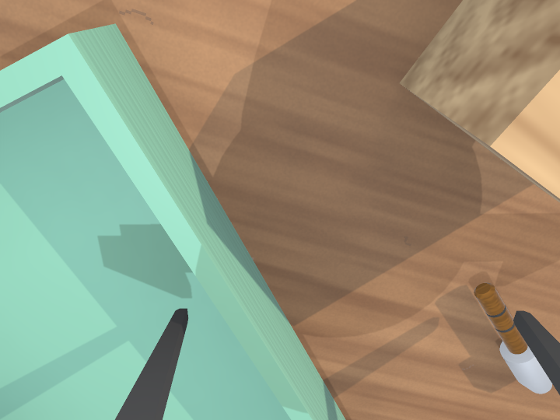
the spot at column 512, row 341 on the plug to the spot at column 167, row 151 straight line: 12 cm
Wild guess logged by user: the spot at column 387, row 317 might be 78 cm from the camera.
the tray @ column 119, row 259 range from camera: 13 cm
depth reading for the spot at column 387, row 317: 15 cm
